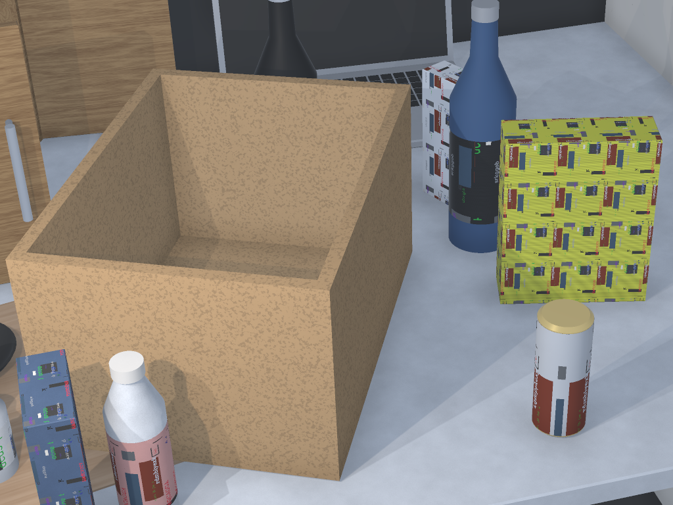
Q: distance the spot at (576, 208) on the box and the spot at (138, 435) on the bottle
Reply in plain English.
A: The 3D distance between the spot at (576, 208) on the box and the spot at (138, 435) on the bottle comes to 54.1 centimeters.
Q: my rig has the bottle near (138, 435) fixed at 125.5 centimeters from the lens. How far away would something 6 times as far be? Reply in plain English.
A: That comes to 753 centimeters.
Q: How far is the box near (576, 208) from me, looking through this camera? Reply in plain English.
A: The camera sees the box near (576, 208) at a depth of 153.7 centimeters.
